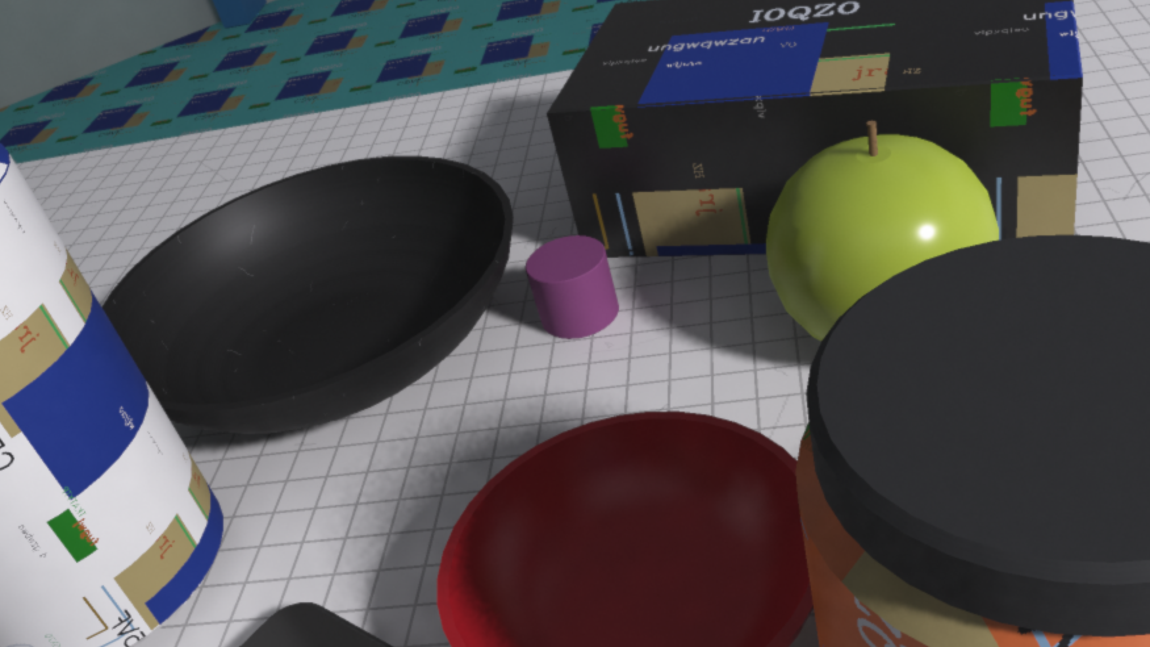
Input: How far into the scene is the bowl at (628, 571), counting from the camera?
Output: 29.3 cm.
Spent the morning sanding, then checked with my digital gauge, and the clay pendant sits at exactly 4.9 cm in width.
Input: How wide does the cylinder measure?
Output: 2.7 cm.
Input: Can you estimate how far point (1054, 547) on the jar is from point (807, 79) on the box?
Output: 24.6 cm.
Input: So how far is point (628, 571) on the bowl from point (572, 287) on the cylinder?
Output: 11.4 cm.
